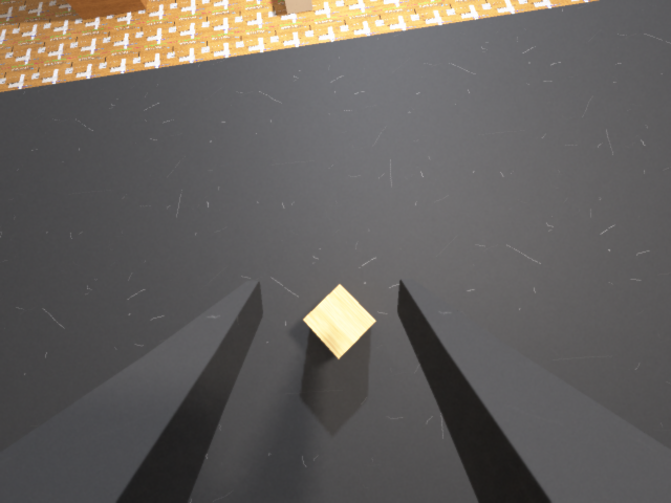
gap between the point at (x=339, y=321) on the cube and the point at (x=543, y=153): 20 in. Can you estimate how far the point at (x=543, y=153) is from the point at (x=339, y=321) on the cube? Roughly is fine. 20 in.
